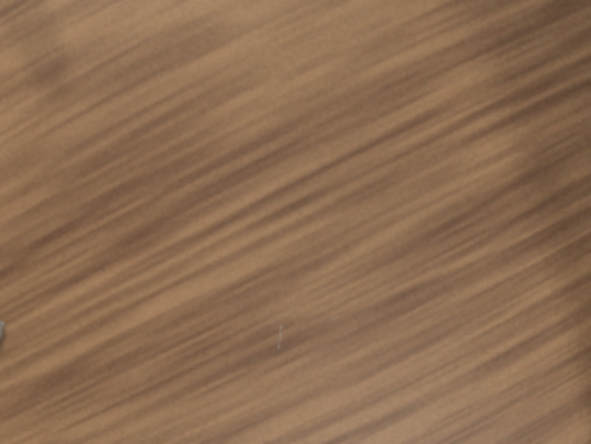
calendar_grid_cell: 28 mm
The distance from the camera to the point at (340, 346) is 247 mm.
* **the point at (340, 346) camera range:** 247 mm
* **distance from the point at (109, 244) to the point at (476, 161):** 133 mm
